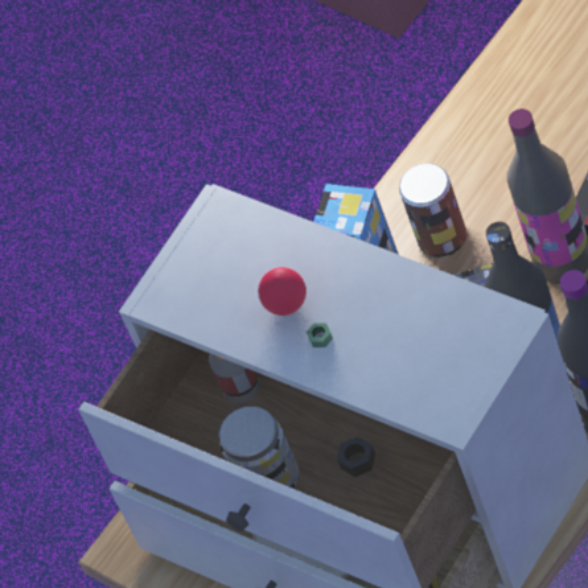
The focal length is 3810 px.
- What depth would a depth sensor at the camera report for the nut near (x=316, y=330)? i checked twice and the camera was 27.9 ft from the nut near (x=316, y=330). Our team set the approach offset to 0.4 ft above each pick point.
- 27.9 ft.
